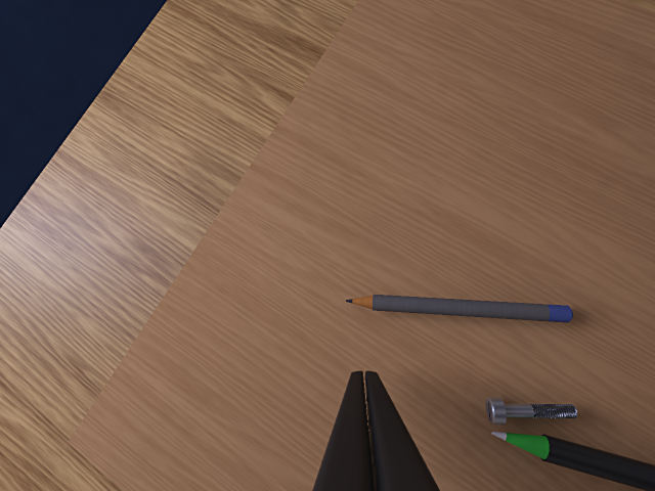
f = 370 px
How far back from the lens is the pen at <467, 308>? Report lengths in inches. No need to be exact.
7
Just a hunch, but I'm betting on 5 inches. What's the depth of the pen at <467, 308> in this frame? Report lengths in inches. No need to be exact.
7
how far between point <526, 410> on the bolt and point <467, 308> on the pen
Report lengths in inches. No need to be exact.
2
